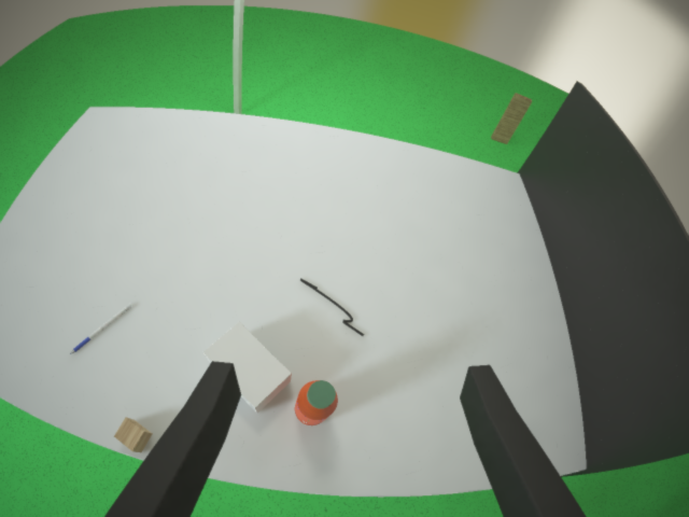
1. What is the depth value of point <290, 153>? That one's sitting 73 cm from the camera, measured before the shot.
73 cm
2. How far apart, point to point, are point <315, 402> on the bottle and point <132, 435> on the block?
about 25.9 cm
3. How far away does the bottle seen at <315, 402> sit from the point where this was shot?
about 33.6 cm
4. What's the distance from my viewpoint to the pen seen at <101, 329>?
about 43.3 cm
